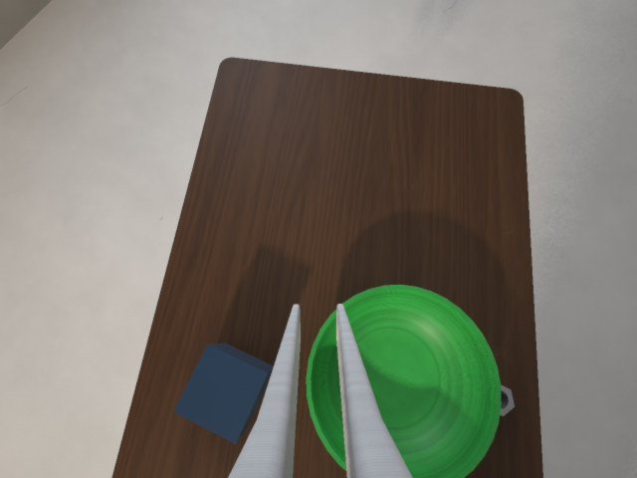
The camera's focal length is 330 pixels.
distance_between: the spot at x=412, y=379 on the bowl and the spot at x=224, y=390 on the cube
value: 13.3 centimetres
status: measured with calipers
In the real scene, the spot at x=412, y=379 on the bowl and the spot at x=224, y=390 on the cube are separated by 13.3 centimetres, point to point.
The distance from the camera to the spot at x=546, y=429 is 23.9 centimetres.
